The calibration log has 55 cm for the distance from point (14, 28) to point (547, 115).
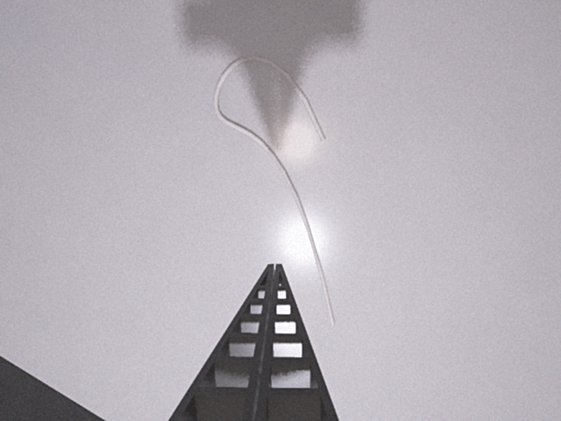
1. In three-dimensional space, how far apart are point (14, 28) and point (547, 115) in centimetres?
55
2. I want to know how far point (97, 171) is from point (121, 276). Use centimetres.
13.7
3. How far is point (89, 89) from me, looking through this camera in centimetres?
31.3
